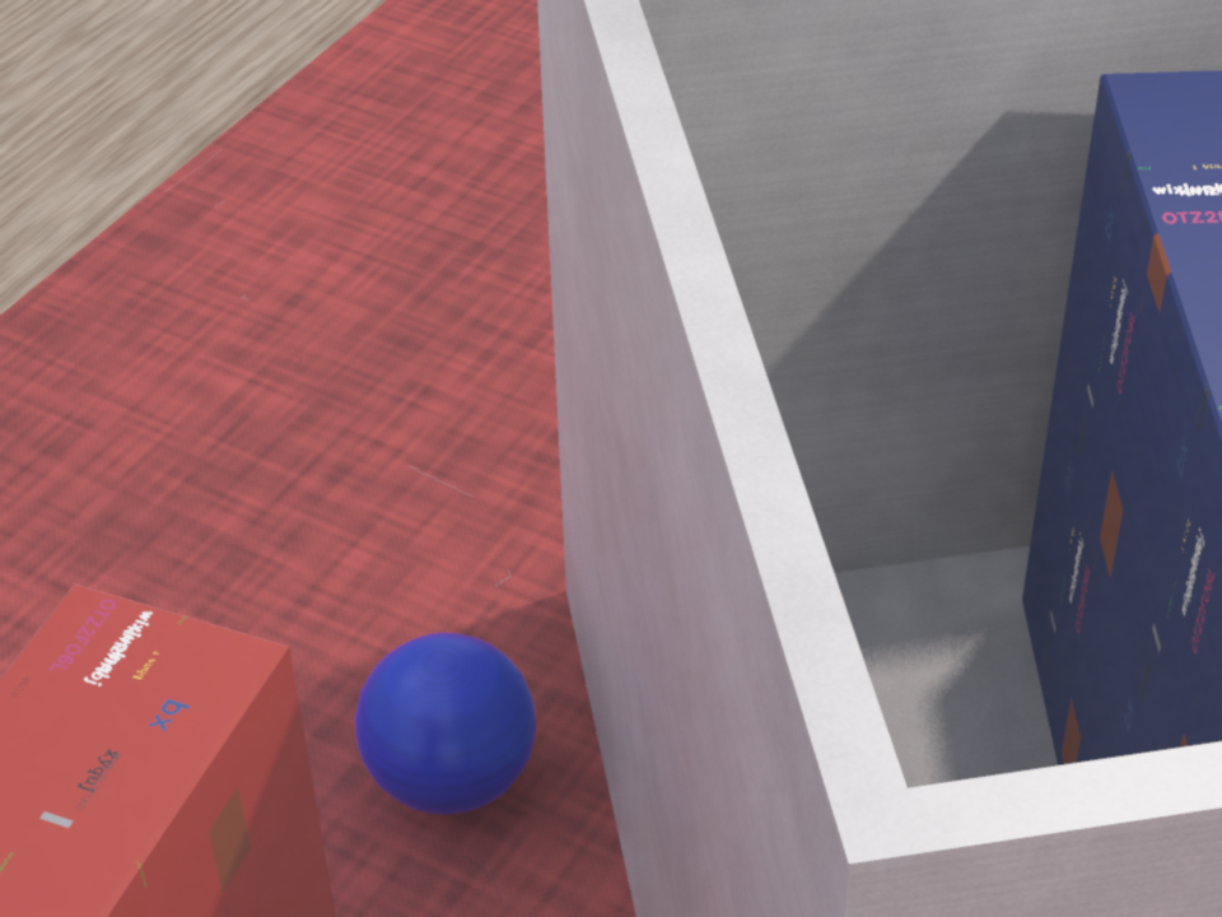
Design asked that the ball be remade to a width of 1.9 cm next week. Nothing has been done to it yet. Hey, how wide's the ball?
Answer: 4.2 cm.
